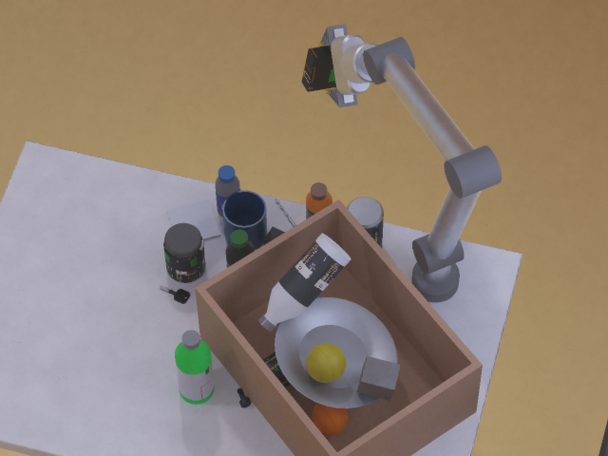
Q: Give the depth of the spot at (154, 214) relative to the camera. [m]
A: The spot at (154, 214) sits 3.85 m from the camera.
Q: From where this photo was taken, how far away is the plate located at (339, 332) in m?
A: The depth of the plate located at (339, 332) is 3.61 m.
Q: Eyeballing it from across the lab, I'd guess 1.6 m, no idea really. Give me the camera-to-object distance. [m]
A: Seen from the camera, the plate located at (339, 332) lies at a depth of 3.61 m.
